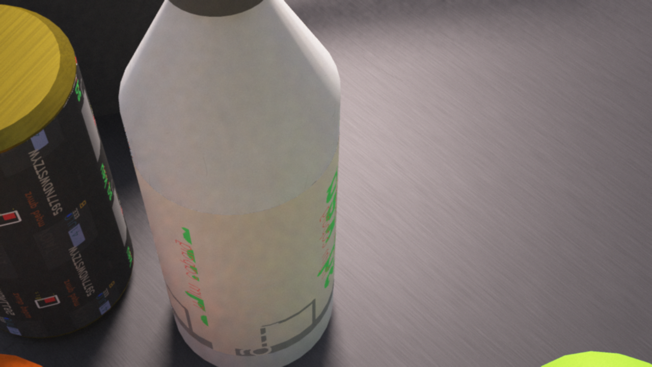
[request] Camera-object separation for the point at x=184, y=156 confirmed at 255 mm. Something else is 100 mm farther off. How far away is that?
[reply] 355 mm
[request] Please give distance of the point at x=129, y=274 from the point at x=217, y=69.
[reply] 164 mm
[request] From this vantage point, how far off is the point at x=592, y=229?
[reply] 405 mm
